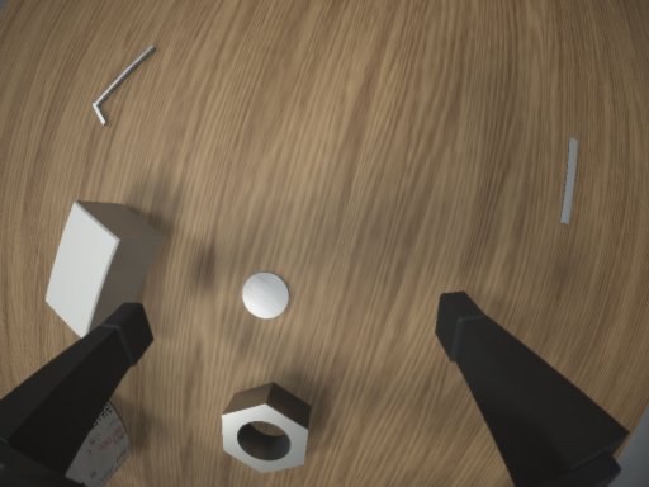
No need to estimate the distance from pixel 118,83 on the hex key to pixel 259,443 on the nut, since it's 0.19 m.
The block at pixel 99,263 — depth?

It's 0.092 m away.

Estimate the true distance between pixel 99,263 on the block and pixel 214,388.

It comes to 0.078 m.

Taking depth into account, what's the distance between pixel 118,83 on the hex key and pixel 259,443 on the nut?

0.19 m, as you mentioned.

